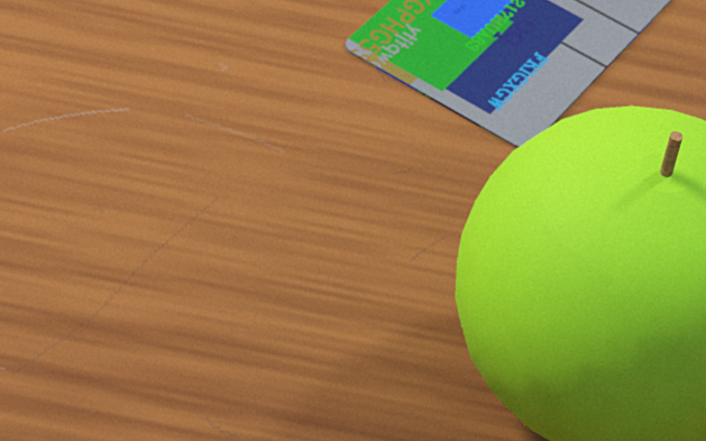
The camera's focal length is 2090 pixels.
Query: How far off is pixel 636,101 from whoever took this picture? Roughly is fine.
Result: 50 cm
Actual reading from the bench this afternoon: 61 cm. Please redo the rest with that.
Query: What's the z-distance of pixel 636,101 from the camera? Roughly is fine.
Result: 61 cm
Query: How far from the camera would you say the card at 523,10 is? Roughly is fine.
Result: 63 cm
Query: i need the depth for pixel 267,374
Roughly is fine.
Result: 53 cm
